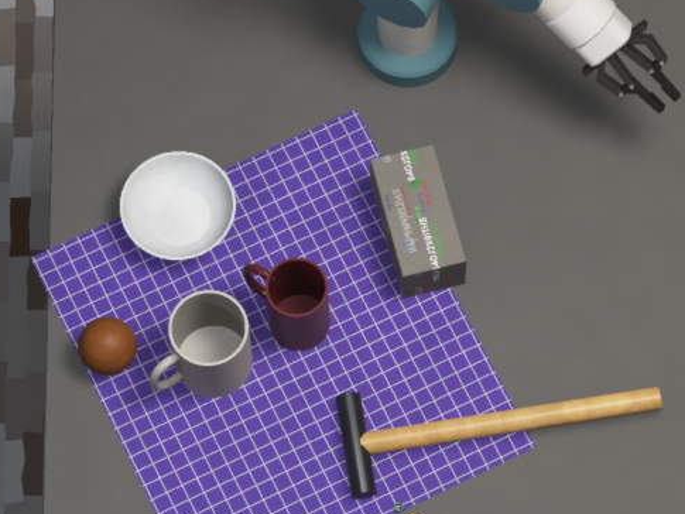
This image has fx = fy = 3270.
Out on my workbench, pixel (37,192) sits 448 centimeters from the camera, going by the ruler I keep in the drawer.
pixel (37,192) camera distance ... 448 centimeters
